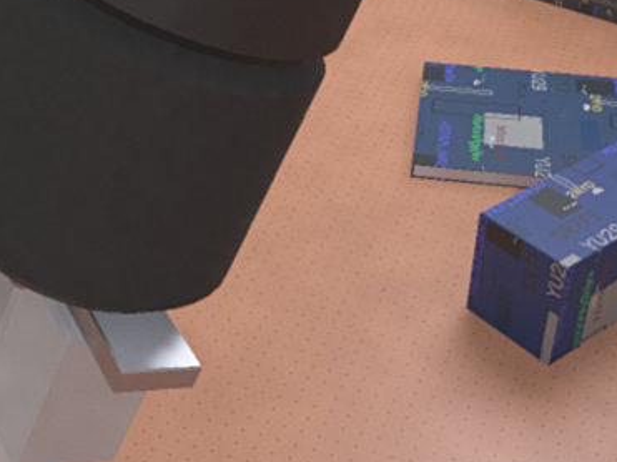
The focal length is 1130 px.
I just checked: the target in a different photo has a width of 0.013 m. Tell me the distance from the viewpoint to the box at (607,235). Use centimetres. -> 64.3
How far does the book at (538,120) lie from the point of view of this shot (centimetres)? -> 85.8
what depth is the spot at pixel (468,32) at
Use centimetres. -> 99.6
